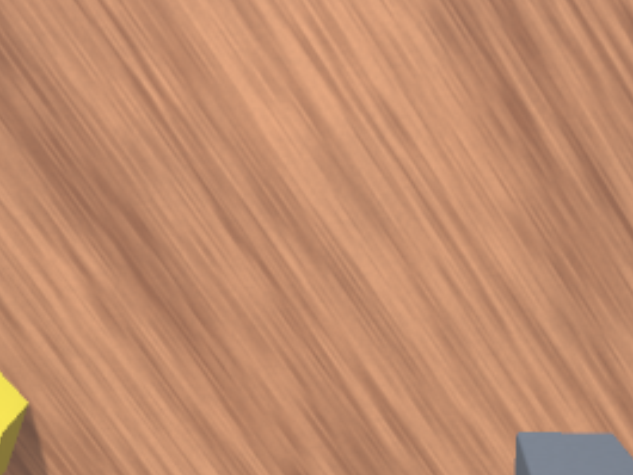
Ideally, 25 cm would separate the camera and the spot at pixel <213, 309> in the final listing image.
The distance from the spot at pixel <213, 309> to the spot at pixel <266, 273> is 1 cm.
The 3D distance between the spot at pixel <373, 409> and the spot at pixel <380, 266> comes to 2 cm.
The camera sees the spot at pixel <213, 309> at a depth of 14 cm.
